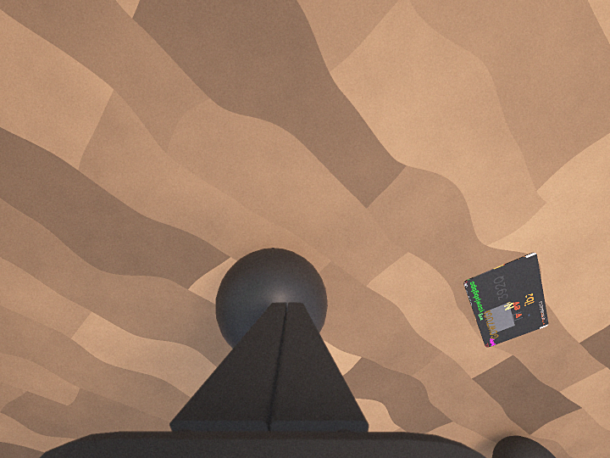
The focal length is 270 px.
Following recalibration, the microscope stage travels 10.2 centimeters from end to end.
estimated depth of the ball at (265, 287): 13.7 centimeters
